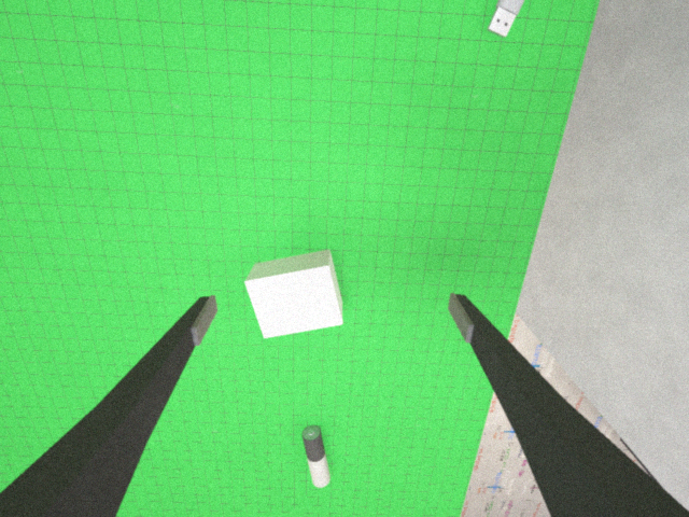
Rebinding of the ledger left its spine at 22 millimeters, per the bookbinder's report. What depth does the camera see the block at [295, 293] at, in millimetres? ~258 millimeters
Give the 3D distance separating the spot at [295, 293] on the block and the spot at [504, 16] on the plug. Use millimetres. ~218 millimeters
